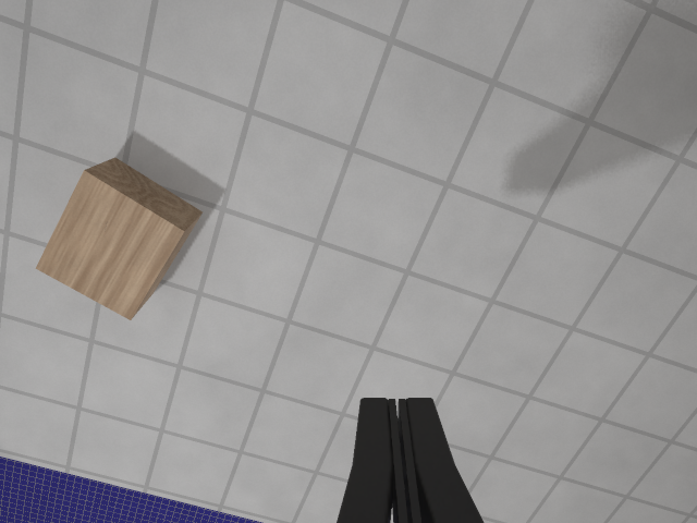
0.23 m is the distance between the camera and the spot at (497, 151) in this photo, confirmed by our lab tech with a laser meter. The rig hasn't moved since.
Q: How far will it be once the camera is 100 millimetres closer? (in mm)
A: 130 millimetres
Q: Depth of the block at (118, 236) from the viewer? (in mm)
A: 214 millimetres
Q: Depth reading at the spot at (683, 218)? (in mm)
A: 243 millimetres
